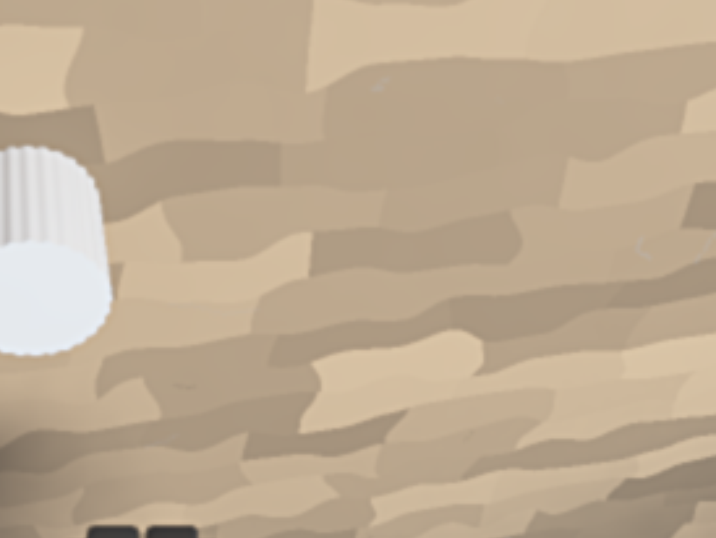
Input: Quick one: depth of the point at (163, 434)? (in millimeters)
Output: 180 mm
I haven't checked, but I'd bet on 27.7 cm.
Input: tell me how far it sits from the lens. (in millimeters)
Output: 180 mm
